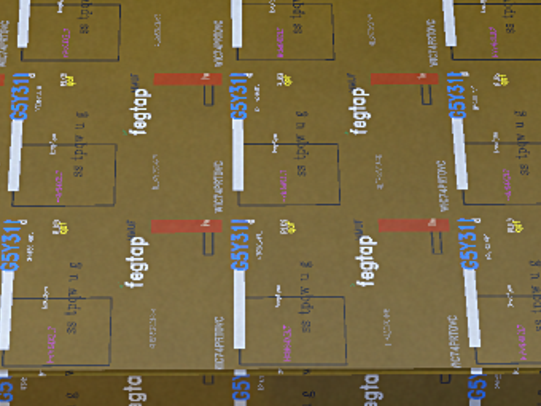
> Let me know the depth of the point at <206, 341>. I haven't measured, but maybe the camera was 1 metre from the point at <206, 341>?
0.834 metres
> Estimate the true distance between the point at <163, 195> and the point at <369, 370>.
0.078 metres
